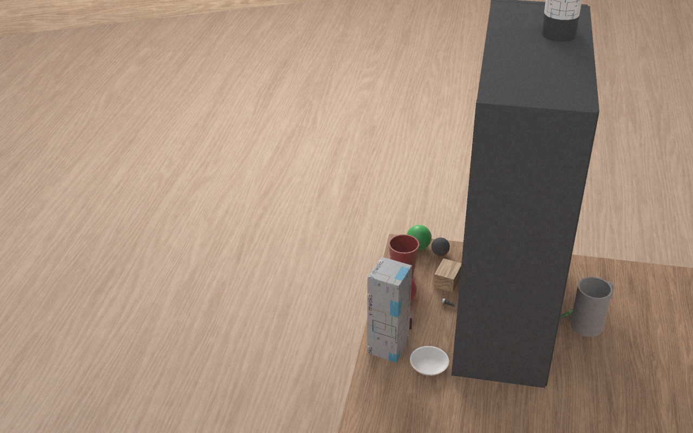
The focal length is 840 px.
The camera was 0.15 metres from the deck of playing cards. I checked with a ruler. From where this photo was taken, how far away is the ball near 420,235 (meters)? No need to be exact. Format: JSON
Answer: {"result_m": 1.9}
